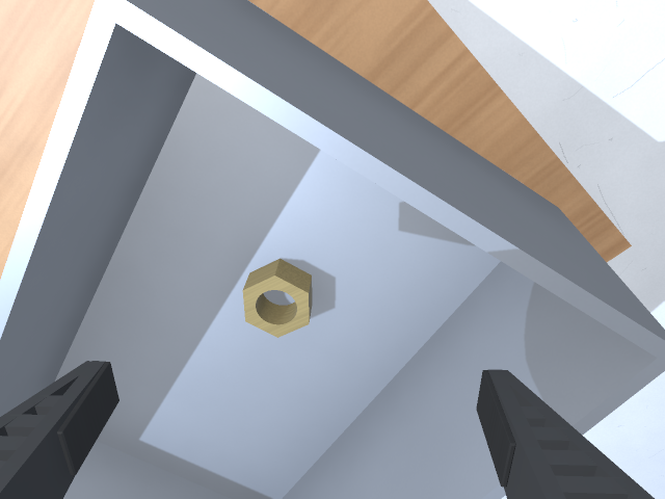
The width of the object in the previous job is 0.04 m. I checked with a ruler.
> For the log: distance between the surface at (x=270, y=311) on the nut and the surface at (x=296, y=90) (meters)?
~0.12 m
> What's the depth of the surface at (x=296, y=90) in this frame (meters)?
~0.102 m
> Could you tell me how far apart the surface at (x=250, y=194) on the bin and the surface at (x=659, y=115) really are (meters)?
~0.146 m
